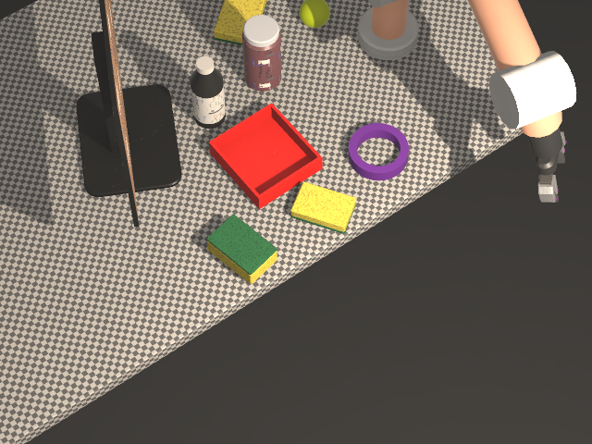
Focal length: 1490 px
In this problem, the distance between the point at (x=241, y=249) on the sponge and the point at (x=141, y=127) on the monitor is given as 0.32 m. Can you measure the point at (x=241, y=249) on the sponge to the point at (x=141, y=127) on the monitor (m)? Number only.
0.32
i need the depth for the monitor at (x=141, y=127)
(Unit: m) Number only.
2.6
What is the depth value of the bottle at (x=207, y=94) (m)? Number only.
2.52
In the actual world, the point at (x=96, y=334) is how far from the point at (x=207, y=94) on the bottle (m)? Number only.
0.45
